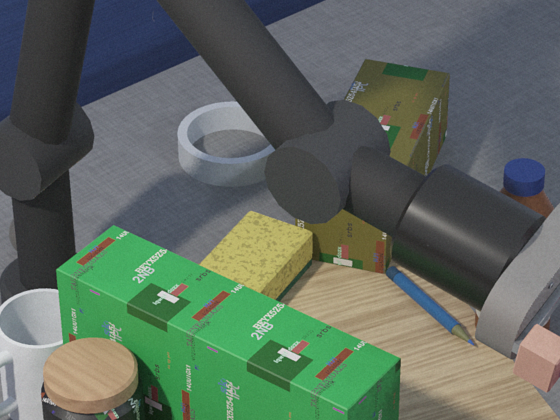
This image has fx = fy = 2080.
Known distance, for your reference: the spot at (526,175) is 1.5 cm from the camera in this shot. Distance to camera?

I think there's been a mix-up: it looks like 1.5 m, not 1.5 cm.

